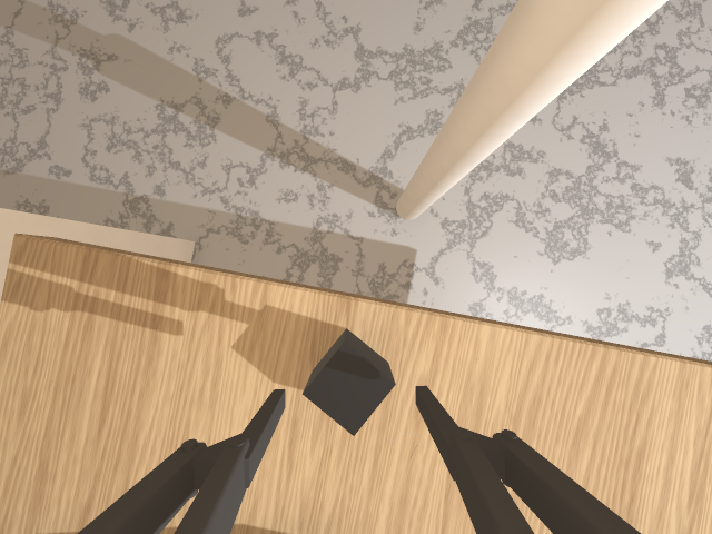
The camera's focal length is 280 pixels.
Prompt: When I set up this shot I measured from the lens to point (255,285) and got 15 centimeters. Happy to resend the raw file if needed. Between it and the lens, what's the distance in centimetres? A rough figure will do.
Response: 15 centimeters

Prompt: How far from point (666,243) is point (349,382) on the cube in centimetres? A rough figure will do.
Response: 108 centimeters

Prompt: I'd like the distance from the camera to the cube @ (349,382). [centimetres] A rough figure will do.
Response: 12 centimeters

